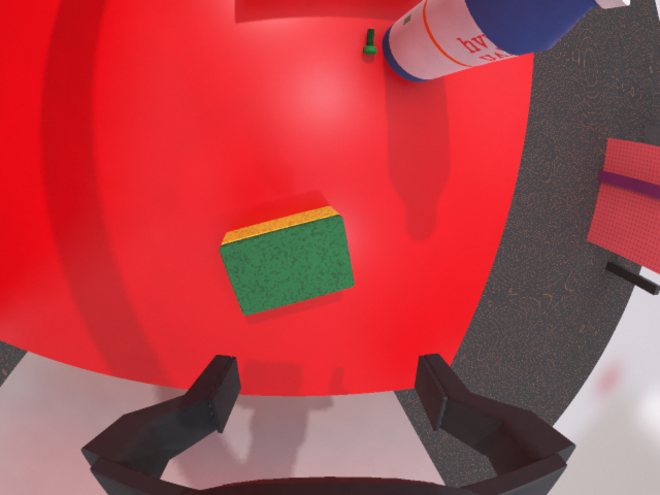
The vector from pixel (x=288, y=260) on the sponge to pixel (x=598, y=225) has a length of 229.8 cm.
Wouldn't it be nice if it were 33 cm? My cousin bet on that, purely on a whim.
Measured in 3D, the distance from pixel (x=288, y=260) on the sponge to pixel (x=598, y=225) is 229.8 cm.
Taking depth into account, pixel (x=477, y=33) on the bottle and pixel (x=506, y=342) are 200.7 cm apart.
